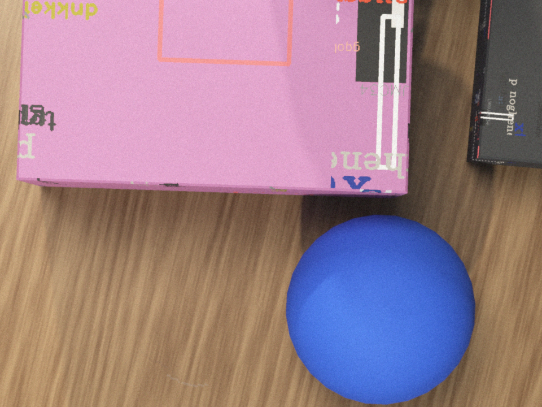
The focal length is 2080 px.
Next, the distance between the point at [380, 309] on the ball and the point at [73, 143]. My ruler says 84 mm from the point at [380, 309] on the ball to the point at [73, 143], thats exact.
84 mm

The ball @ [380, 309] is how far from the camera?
501 mm

